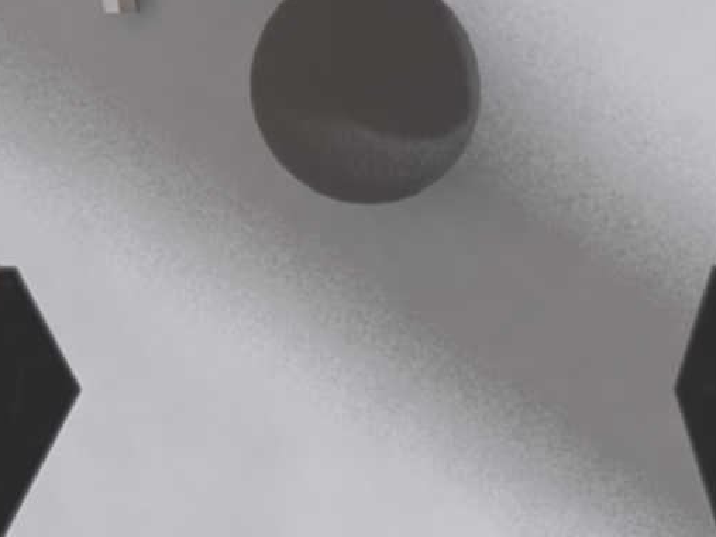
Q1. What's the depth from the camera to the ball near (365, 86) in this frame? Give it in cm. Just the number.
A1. 11.1

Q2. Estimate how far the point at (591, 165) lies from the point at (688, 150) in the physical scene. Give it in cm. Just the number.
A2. 1.9

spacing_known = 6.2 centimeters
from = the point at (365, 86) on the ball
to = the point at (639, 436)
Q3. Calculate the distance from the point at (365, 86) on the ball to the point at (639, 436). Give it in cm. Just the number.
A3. 6.2

